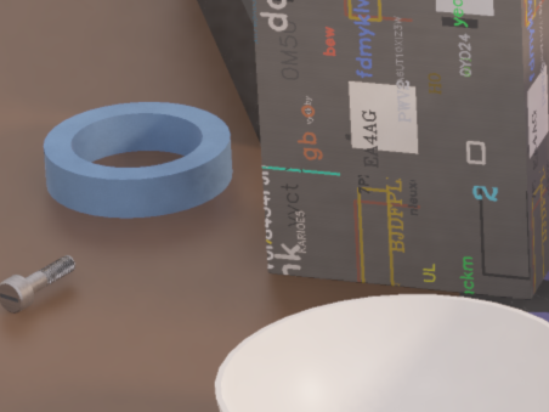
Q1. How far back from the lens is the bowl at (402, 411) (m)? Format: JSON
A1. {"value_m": 2.47}

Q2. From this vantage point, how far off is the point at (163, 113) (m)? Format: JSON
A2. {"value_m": 2.82}

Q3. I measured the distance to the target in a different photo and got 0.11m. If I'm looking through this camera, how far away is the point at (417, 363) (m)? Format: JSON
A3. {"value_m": 2.48}

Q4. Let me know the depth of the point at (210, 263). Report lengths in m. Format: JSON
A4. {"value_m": 2.69}

